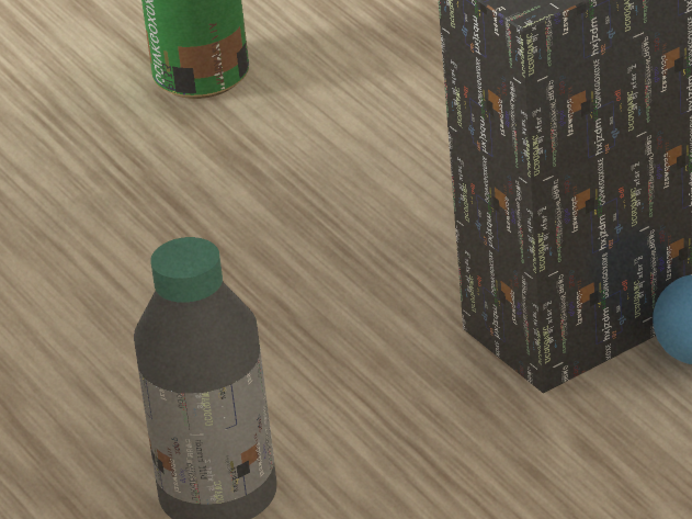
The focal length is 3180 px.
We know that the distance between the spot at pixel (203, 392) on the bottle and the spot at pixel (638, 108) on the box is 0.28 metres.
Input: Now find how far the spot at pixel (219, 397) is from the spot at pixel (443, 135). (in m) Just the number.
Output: 0.38
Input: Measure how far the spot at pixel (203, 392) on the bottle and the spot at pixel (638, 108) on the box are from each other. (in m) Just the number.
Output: 0.28
